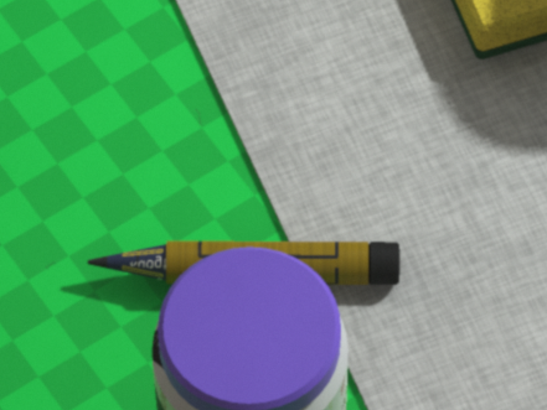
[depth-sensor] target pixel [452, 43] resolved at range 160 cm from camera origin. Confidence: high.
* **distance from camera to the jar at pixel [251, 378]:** 135.2 cm
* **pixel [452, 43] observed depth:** 160 cm
